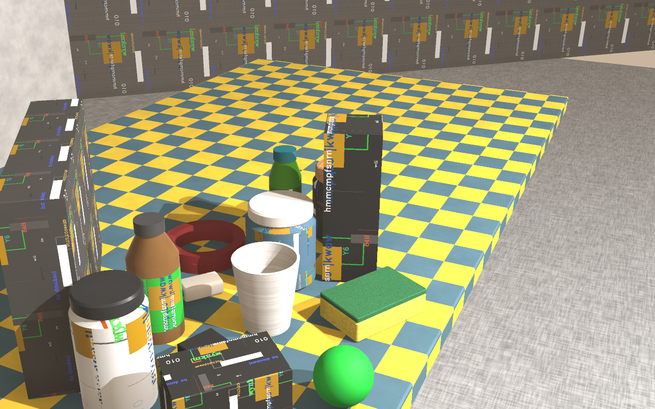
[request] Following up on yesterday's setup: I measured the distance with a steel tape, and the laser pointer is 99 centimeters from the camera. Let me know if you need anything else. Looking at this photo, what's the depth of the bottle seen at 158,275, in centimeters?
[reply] About 70.7 centimeters
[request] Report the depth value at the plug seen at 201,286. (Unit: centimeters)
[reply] About 81.2 centimeters
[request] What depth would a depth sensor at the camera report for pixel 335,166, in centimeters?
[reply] About 79.5 centimeters
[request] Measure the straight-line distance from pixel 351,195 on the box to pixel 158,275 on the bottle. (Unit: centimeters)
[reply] About 23.1 centimeters
